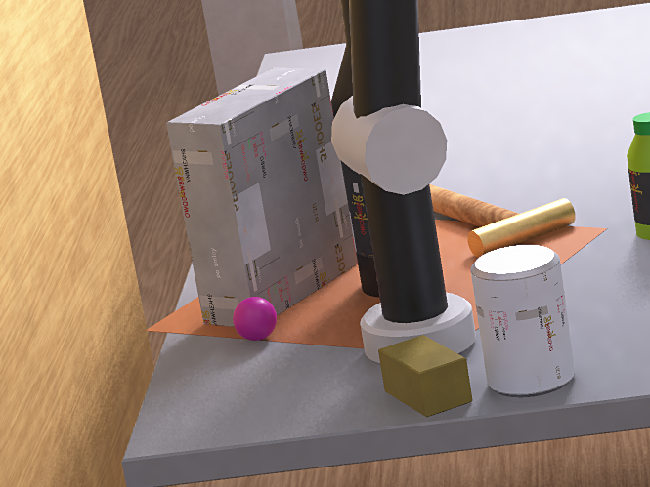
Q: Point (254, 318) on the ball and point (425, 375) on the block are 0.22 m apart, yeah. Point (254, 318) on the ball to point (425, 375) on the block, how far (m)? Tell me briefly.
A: It comes to 0.22 m.
